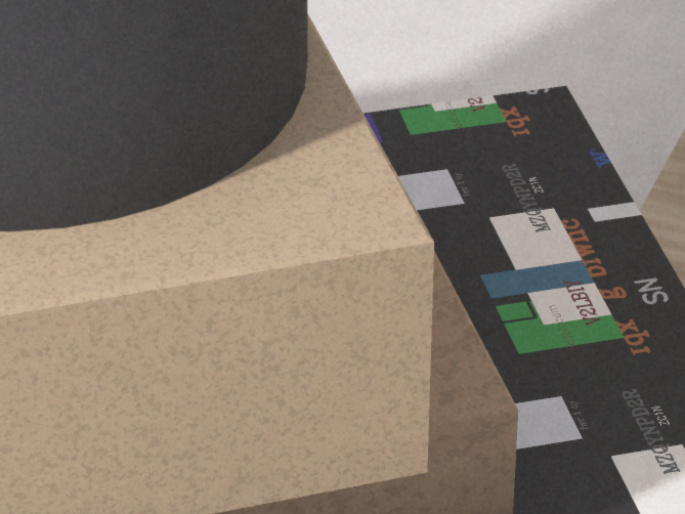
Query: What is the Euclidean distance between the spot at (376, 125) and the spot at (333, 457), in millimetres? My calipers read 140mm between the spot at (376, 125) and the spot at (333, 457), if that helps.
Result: 140mm
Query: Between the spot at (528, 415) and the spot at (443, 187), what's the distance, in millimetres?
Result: 67mm
